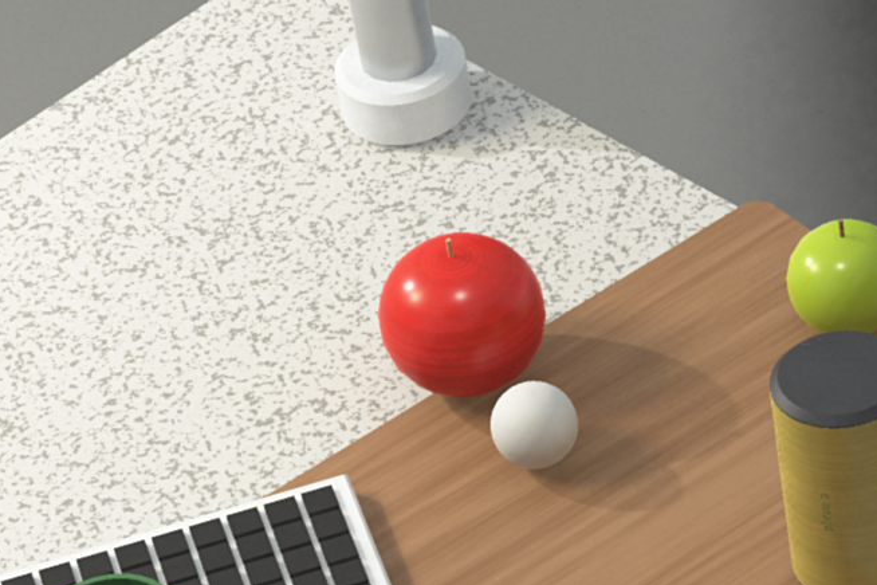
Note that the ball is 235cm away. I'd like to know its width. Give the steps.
Distance from the camera = 235.0 cm (given)
Edges: (503, 394), (564, 455)
Span in pixels = √((564 - 503)² + (455 - 394)²) = 86 px
Focal length ≈ 4830 px
Physical span = distance from the camera × span in pixels / focal length = 235.0 × 86 / 4830 = 4.2 cm
